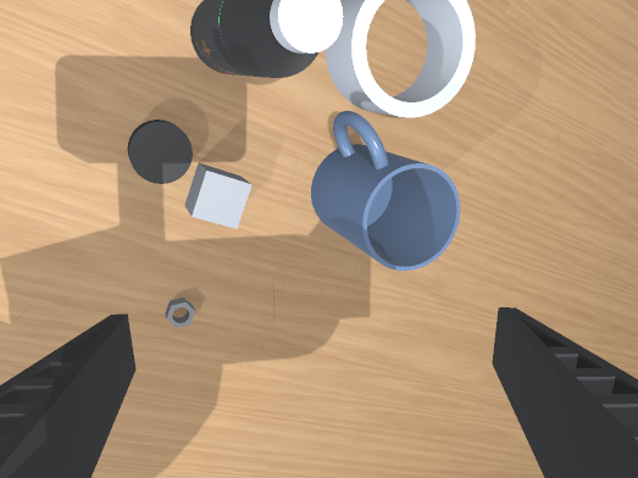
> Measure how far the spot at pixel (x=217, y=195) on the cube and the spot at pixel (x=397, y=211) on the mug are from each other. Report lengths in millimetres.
150 millimetres.
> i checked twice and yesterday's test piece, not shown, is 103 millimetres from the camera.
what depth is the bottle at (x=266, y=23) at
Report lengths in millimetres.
261 millimetres.
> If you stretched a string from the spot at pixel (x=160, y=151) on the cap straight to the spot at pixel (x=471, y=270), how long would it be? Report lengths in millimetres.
303 millimetres.
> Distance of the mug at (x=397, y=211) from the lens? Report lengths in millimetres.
458 millimetres.
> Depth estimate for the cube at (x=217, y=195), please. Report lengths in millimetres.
388 millimetres.
